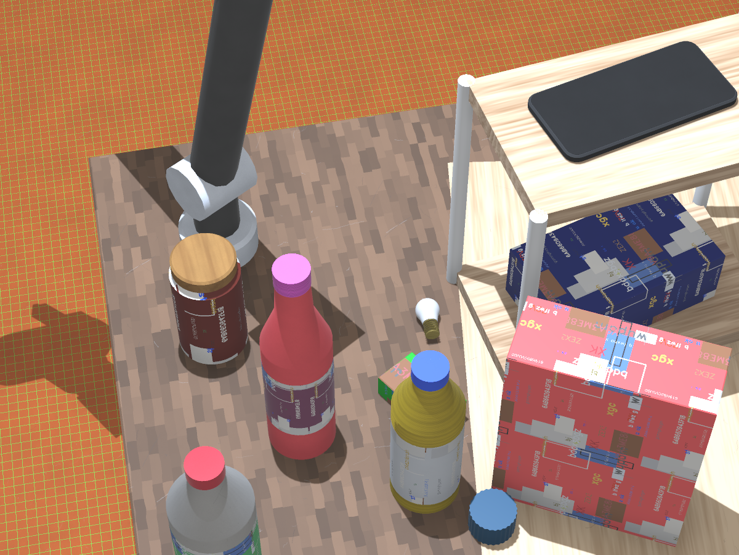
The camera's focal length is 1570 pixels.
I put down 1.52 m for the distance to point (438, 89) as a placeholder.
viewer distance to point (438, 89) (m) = 2.6
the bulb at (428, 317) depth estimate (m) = 1.44
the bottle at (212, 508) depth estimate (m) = 1.16
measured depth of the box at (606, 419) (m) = 1.2
